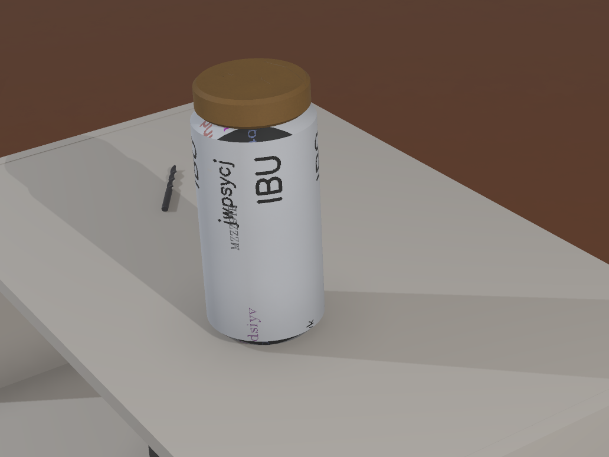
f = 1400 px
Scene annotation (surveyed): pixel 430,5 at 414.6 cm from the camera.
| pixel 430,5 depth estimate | 414.6 cm |
